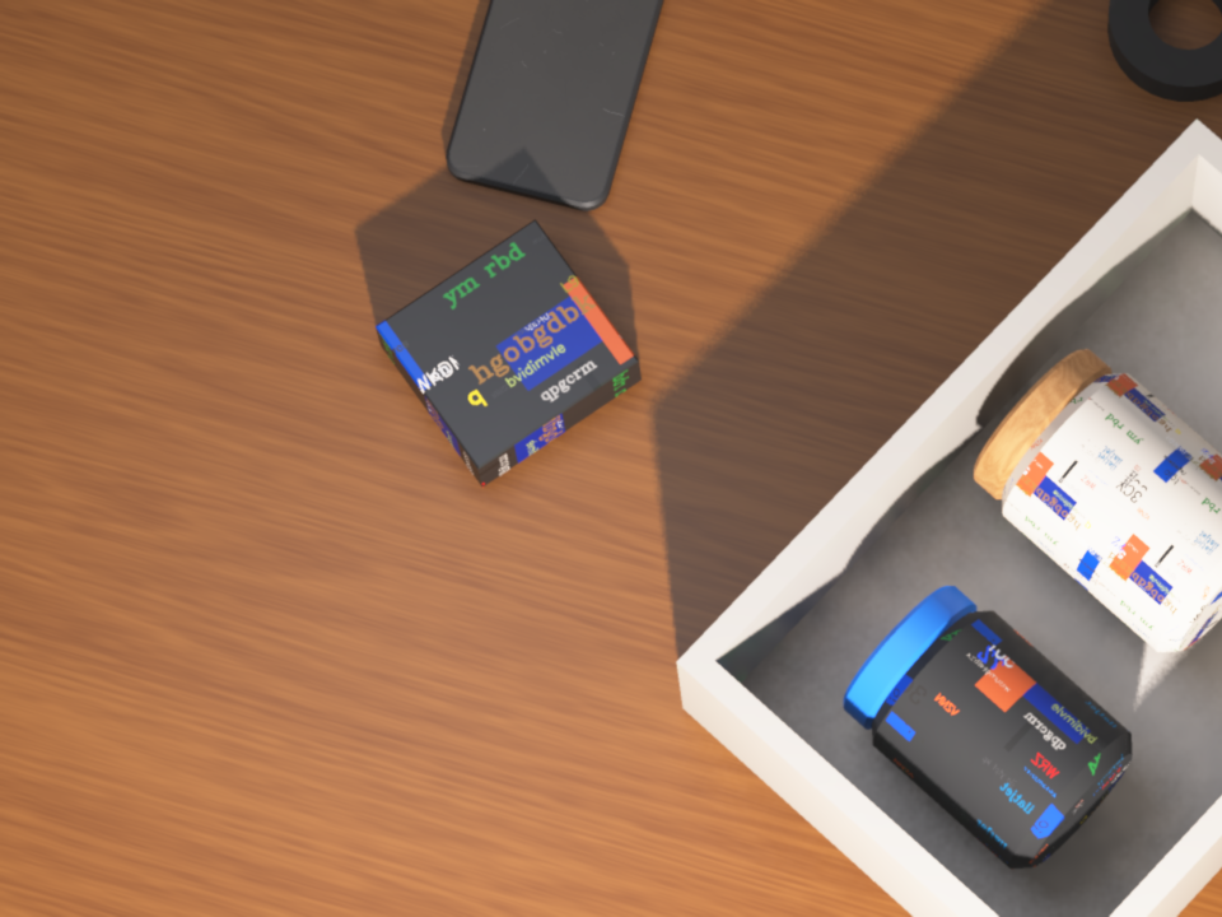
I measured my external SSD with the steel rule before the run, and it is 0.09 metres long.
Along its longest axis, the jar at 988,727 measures 0.11 metres.
